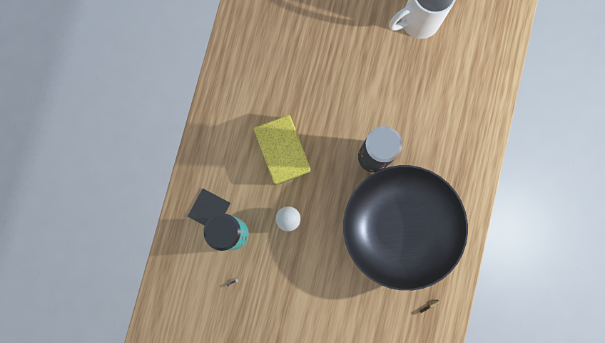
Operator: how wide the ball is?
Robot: 3.7 centimetres
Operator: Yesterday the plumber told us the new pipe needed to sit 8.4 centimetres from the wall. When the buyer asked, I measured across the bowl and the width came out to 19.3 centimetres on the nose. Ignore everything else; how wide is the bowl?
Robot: 19.3 centimetres
